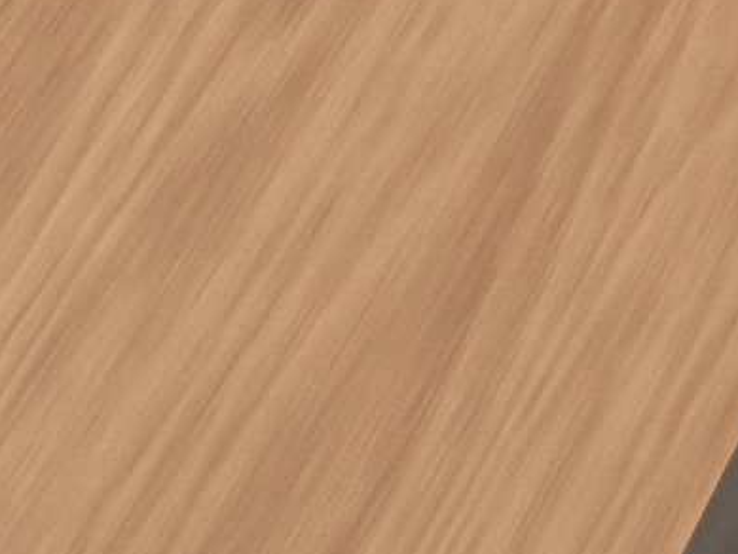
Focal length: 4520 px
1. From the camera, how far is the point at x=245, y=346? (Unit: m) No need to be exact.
It's about 1.6 metres away.
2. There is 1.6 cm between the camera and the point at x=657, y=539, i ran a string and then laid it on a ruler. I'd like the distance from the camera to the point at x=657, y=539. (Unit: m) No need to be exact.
That 1.6 cm doesn't fit this picture. I'd estimate 1.6 metres.
